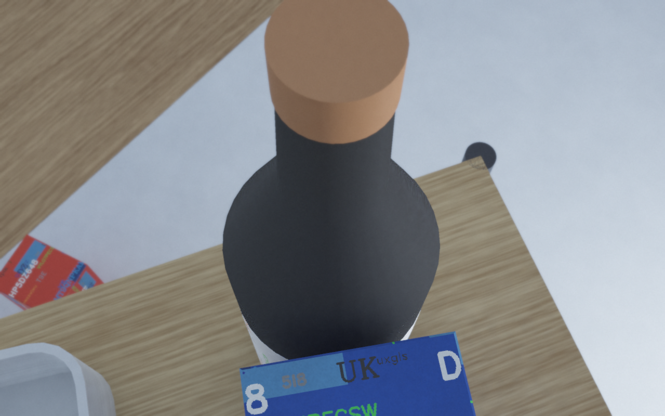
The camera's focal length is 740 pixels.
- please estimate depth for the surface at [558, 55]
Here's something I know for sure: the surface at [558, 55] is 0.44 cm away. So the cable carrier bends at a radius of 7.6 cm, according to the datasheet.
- It looks closer to 104.5 cm, so I'd double-check that 0.44 cm.
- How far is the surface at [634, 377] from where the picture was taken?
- Close to 86.7 cm.
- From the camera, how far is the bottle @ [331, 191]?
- That's 18.4 cm.
